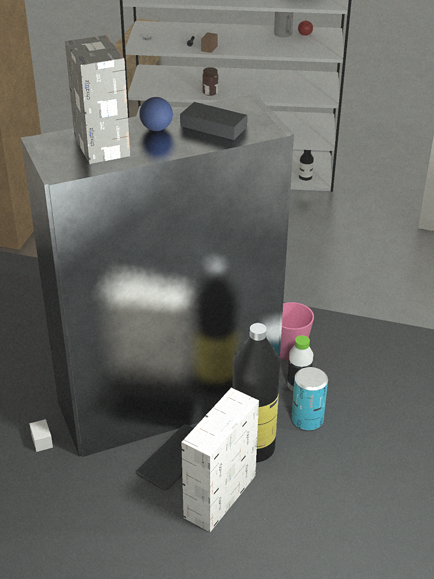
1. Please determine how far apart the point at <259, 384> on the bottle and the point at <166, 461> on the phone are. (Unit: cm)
27 cm.
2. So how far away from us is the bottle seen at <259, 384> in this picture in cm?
172 cm.
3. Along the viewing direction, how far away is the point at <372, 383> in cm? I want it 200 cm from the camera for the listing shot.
203 cm.
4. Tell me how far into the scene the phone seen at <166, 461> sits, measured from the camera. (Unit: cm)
184 cm.
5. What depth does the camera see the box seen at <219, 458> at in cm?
163 cm.
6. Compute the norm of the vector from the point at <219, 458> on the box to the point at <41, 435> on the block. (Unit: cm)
42 cm.
